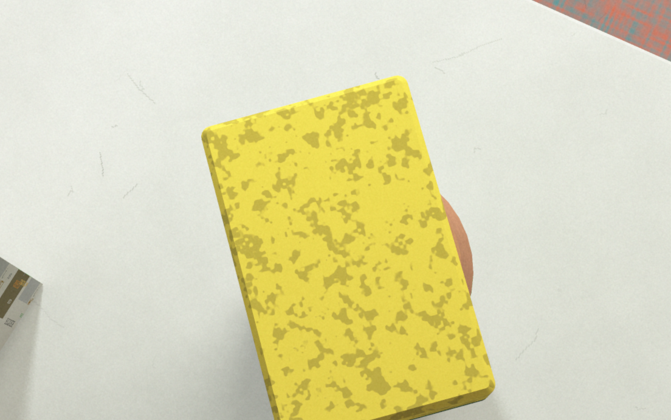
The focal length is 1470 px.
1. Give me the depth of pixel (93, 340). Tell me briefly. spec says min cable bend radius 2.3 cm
Maybe 63 cm.
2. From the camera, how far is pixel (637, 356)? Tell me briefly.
That's 62.1 cm.
